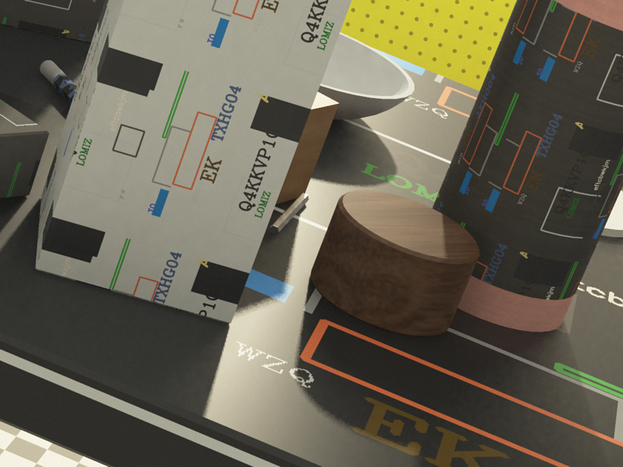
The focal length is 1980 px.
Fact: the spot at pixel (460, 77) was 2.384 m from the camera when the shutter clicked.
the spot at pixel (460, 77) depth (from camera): 2.384 m
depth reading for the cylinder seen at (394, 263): 0.578 m
